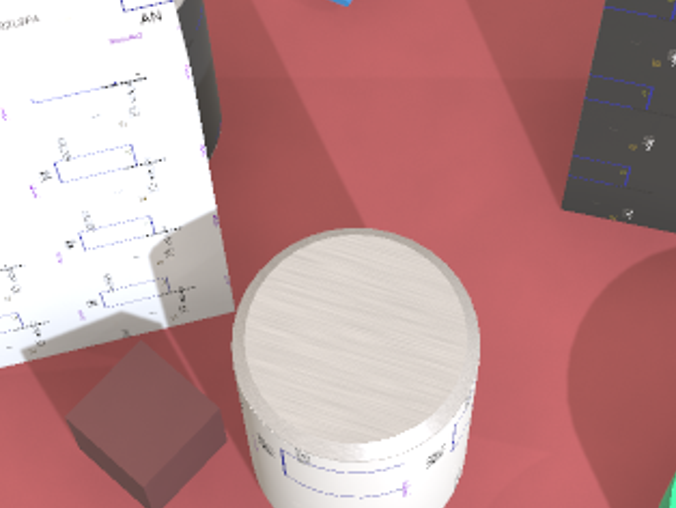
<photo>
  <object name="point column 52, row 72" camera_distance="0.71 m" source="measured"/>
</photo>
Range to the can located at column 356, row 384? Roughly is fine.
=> Depth: 0.77 m.
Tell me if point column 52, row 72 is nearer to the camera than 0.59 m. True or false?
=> false
